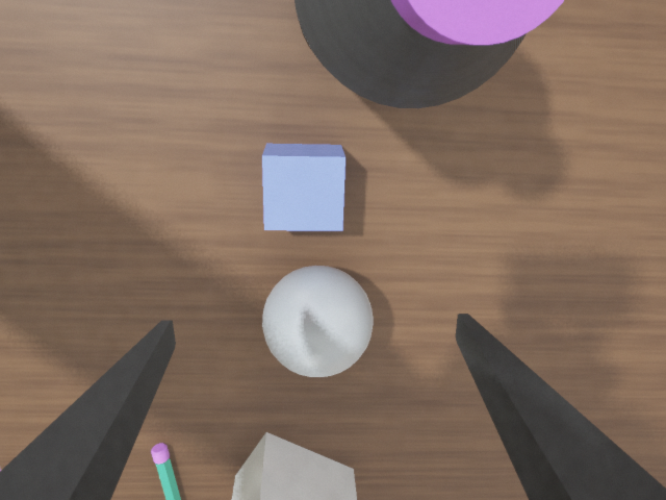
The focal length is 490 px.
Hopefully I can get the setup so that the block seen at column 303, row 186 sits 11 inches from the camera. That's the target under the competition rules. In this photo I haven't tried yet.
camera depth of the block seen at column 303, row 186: 9 inches
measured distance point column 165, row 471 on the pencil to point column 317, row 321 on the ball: 7 inches
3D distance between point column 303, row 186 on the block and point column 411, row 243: 3 inches
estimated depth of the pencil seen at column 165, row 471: 12 inches
